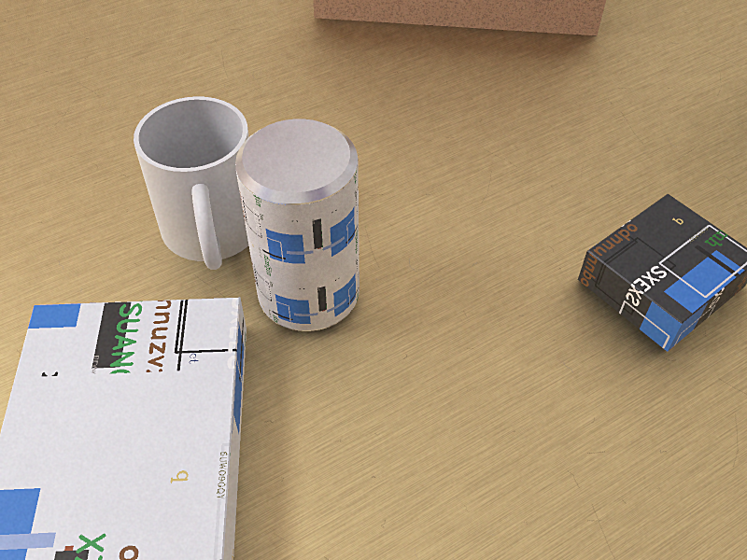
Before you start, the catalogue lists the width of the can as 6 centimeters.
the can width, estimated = 6 centimeters.
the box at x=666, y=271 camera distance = 48 centimeters.
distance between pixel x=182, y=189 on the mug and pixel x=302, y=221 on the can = 10 centimeters.
